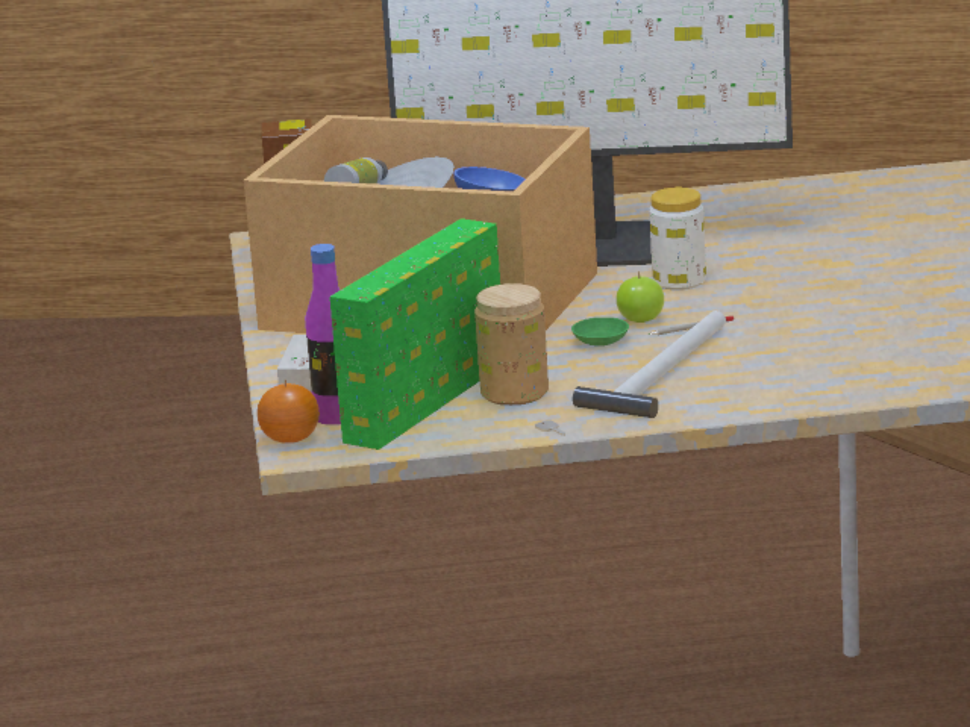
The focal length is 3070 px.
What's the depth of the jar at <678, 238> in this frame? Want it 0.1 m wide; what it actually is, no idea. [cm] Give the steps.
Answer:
Actual size ≈ 7.4 cm
Endpoints: (650, 240), (703, 237)
Size in pixels = √((703 - 650)² + (240 - 237)²) = 53 px
Depth = focal length · actual size / size in pixels = 3070 · 7.4 / 53 = 428.6 cm
